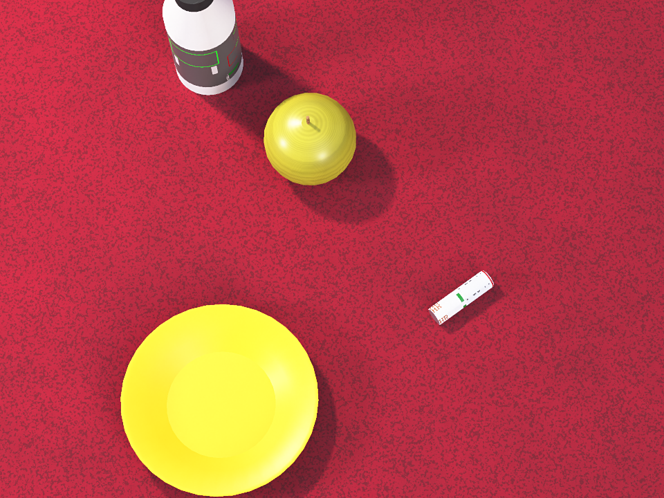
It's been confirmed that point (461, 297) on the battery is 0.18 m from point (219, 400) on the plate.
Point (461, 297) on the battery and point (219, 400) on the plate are 0.18 m apart.
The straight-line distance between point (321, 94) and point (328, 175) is 0.08 m.
